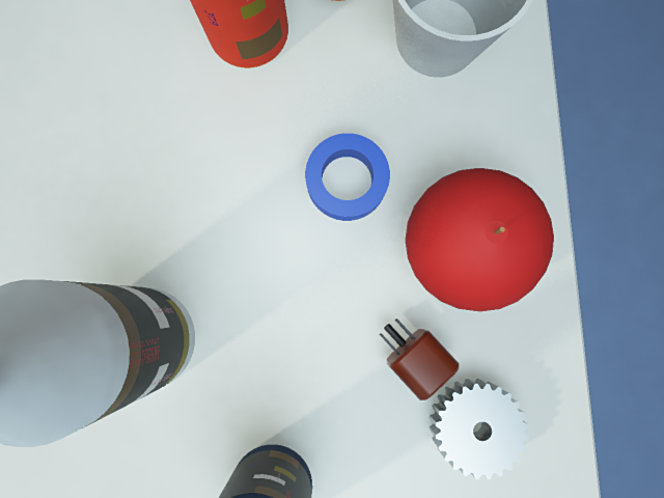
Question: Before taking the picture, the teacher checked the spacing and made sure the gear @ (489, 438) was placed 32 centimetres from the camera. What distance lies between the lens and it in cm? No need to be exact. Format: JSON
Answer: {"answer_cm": 32}

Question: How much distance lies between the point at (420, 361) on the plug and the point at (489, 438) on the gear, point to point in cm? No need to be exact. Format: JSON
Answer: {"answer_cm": 6}

